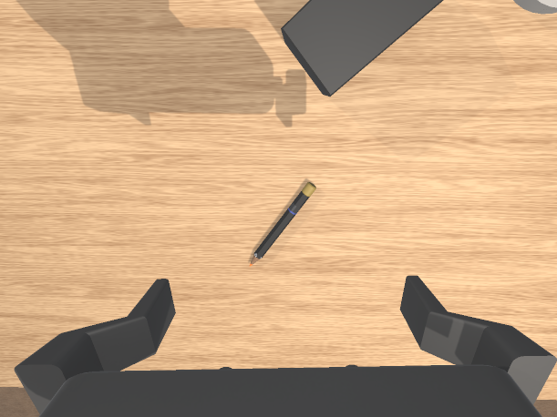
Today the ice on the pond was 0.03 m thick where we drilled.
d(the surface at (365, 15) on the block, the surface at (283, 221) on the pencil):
0.18 m
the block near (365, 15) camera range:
0.16 m
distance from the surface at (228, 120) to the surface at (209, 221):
0.11 m
